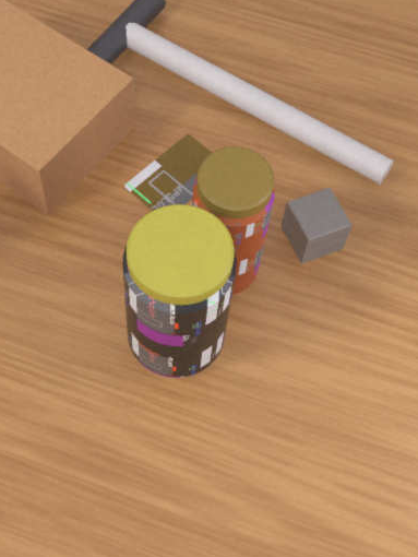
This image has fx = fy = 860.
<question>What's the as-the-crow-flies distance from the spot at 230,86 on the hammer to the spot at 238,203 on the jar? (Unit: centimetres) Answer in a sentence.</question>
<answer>Measured point to point, the spot at 230,86 on the hammer and the spot at 238,203 on the jar are 23.7 cm apart.</answer>
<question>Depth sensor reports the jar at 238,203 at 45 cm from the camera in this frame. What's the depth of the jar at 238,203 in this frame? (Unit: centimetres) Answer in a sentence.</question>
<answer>The jar at 238,203 has a depth from the camera of 45 cm.</answer>
